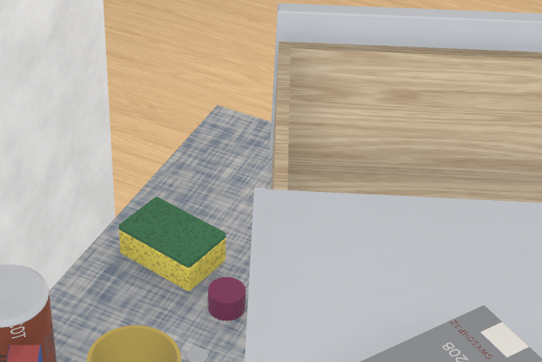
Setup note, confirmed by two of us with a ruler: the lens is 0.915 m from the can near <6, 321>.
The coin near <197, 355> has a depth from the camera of 1.028 m.
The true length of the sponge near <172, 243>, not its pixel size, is 0.098 m.
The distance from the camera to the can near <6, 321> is 0.915 m.
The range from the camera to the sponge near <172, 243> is 1.09 m.
